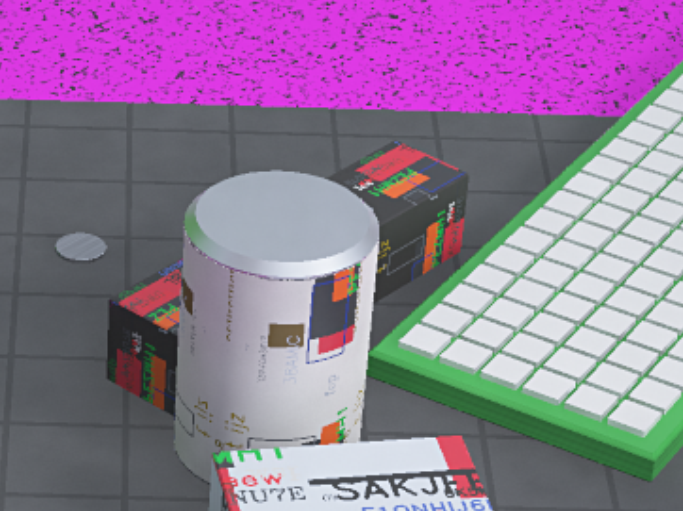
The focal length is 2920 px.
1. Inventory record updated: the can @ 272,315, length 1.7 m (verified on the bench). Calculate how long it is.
Roughly 0.106 m. The 1.7 m figure must have the wrong number or unit.
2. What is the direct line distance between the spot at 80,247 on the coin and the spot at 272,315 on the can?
0.216 m
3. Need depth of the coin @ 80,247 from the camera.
1.285 m
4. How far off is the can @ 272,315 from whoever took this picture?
1.087 m
